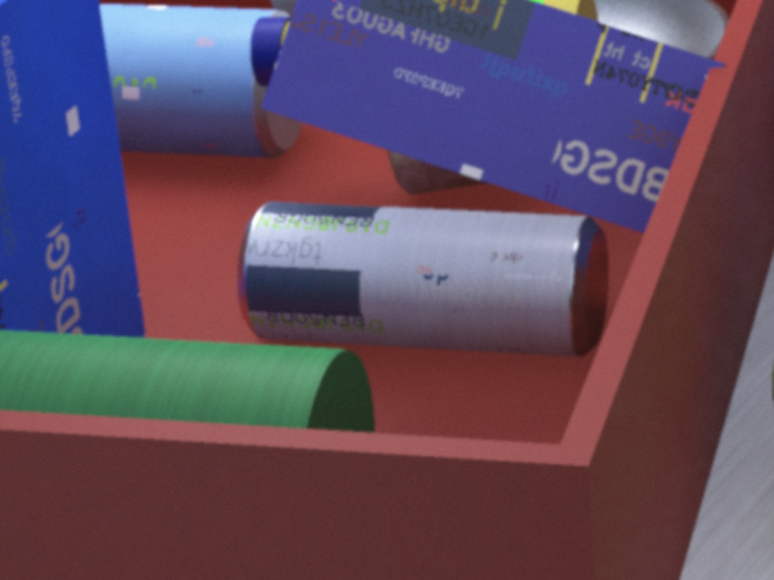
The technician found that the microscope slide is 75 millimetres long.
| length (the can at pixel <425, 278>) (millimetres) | 138 |
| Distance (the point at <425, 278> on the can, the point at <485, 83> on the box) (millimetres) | 82 |
